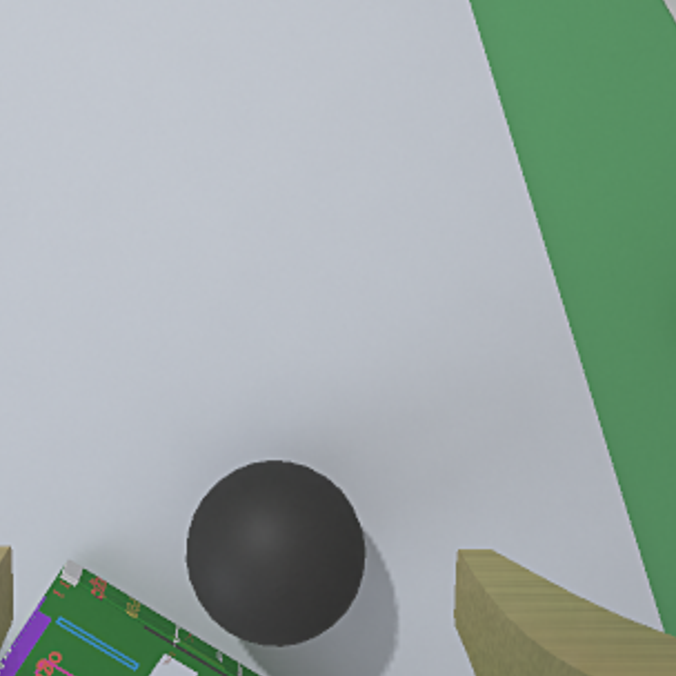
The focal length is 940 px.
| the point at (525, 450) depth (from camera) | 15.5 inches. |
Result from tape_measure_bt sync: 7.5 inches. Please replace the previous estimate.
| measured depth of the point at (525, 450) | 7.5 inches. |
